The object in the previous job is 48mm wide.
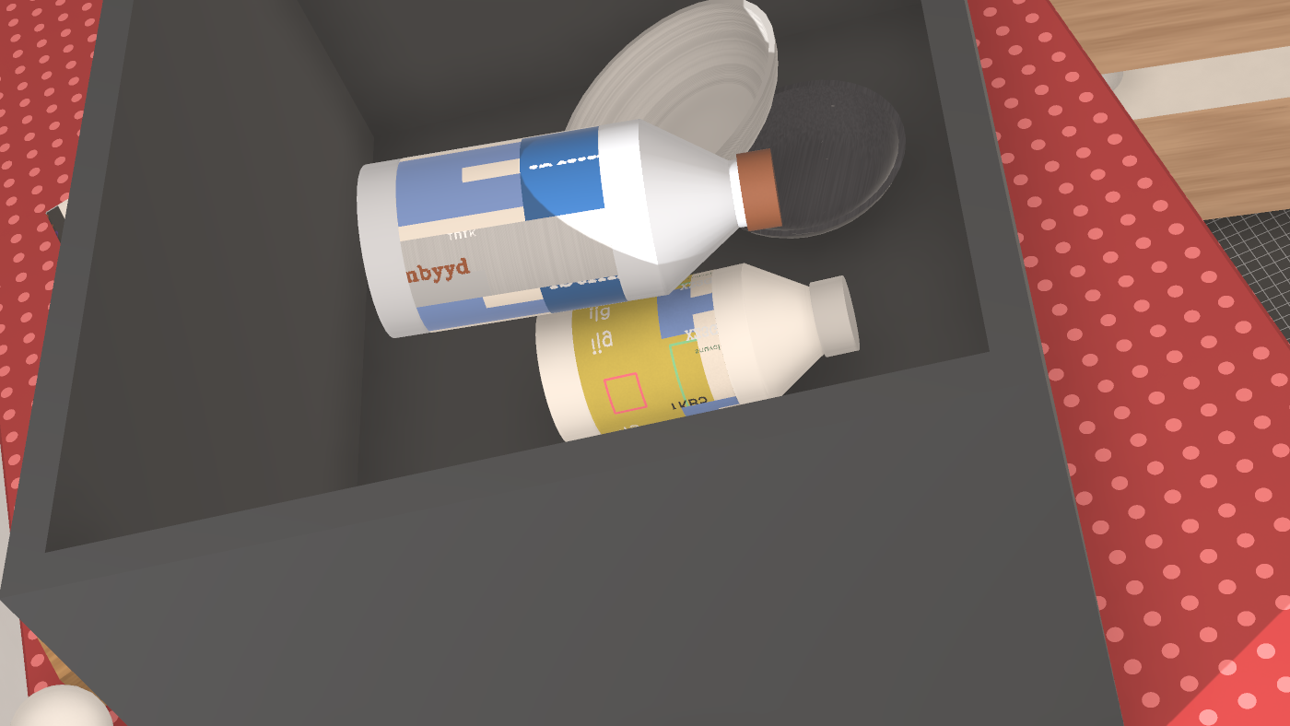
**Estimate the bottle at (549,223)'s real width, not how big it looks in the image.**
about 67mm

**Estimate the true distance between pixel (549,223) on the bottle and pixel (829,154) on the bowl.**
about 181mm

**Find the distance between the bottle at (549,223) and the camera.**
about 765mm

